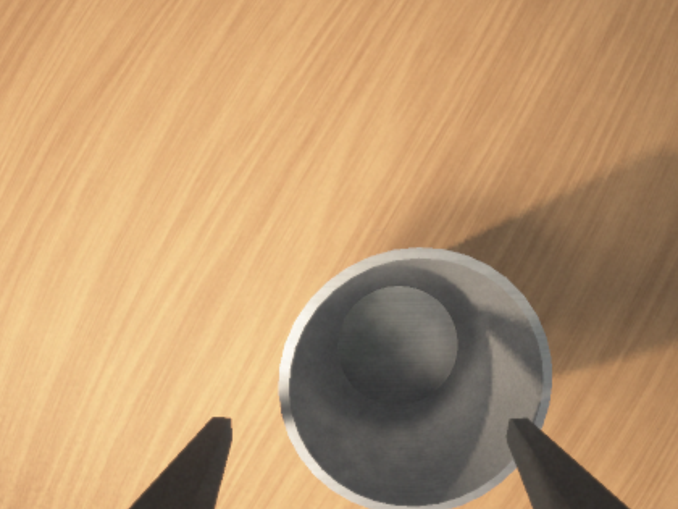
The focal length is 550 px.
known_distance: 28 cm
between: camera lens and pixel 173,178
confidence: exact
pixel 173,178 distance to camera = 28 cm.
